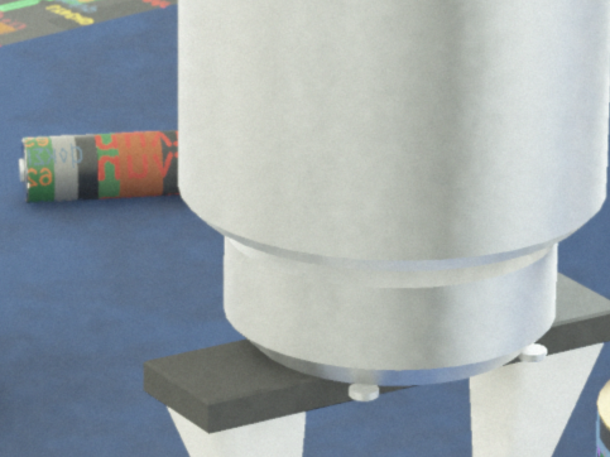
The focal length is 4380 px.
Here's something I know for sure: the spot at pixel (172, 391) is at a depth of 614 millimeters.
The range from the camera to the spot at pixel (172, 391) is 614 millimeters.
